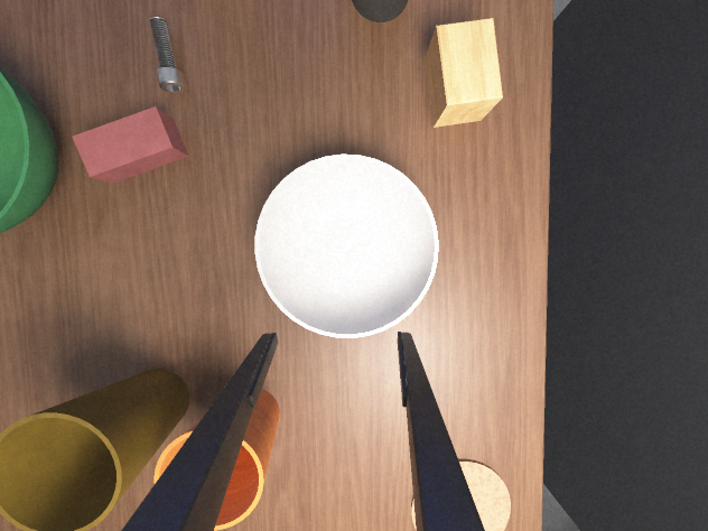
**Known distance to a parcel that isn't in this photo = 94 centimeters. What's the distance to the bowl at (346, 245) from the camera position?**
about 28.4 centimeters

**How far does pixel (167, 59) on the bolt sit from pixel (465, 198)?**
about 26.9 centimeters

